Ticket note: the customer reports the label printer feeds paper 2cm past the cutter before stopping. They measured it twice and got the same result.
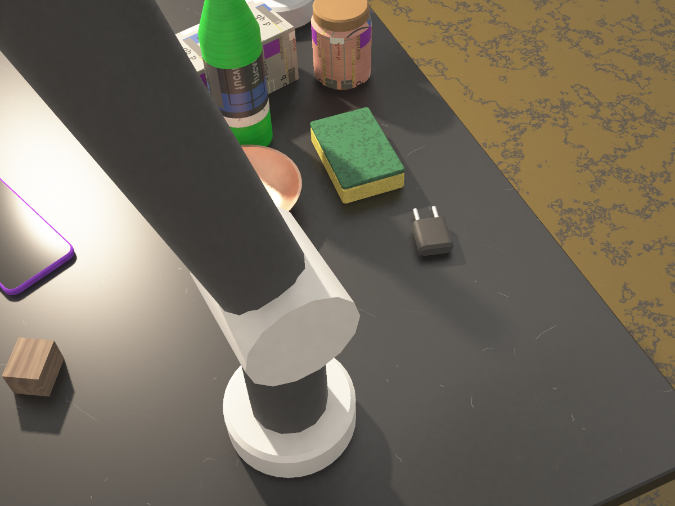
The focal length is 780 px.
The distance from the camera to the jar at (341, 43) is 85cm.
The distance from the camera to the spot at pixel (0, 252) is 76cm.
